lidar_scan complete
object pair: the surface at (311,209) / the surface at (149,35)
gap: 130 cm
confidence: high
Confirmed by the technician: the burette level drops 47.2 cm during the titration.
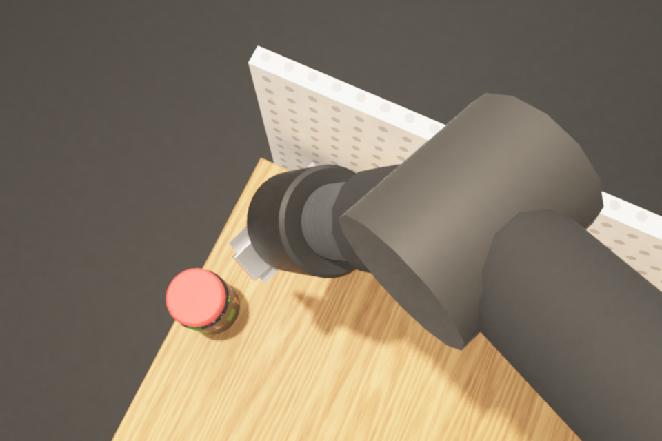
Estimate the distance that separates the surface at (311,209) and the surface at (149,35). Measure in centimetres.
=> 130 cm
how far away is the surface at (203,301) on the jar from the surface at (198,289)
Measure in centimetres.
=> ~1.2 cm
